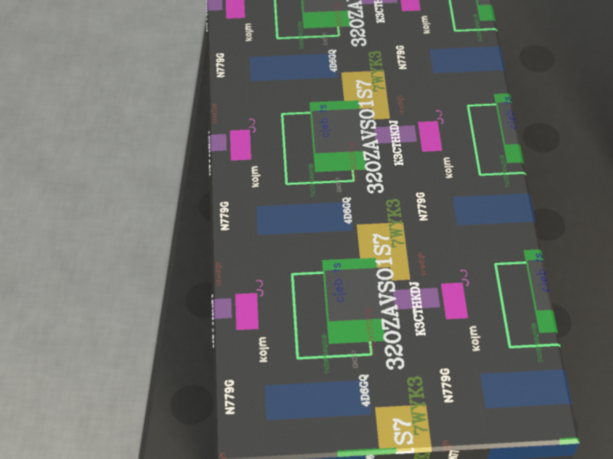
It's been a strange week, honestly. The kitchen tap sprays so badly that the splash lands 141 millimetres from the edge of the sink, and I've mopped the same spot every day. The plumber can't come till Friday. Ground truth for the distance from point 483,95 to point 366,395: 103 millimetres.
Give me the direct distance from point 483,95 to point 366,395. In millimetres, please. 103 millimetres
